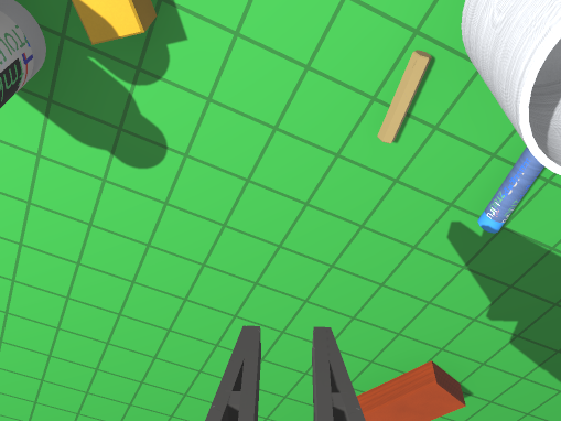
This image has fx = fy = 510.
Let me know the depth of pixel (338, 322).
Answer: ~0.367 m
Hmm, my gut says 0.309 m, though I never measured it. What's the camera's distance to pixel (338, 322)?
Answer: ~0.367 m
